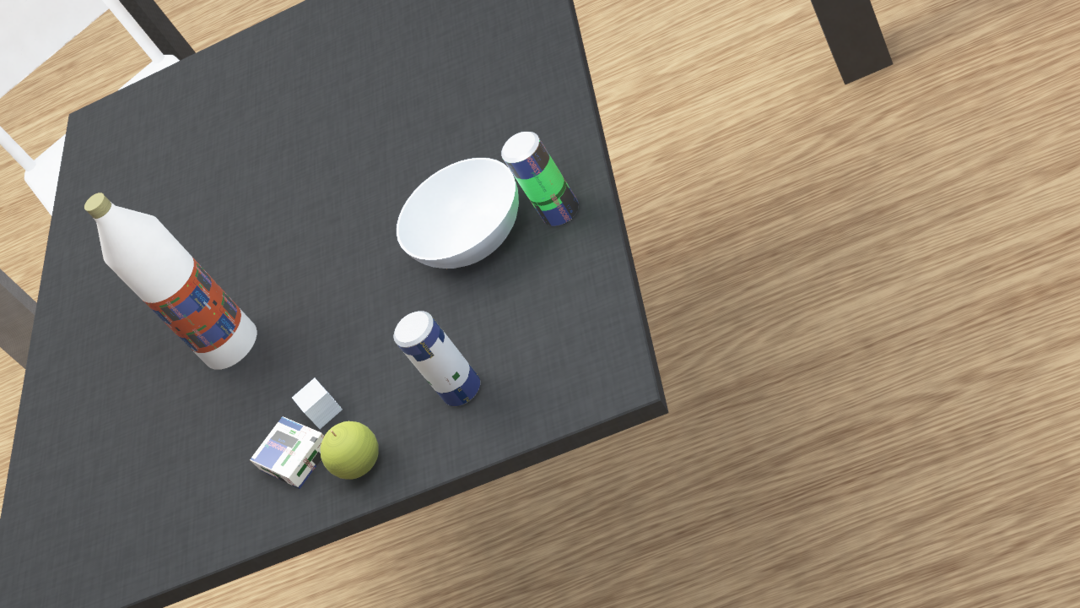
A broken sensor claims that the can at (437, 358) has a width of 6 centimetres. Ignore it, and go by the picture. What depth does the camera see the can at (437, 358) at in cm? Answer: roughly 178 centimetres
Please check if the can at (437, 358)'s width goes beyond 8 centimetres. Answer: no
